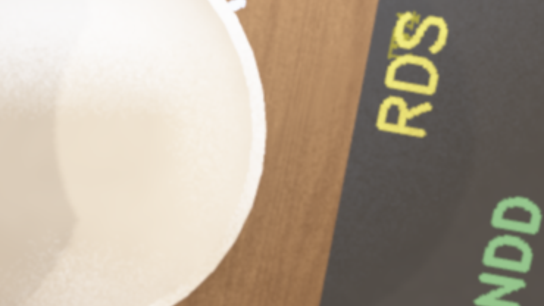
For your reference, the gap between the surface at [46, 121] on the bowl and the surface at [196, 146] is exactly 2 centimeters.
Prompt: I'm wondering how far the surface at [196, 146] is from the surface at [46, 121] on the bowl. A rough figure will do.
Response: 2 centimeters

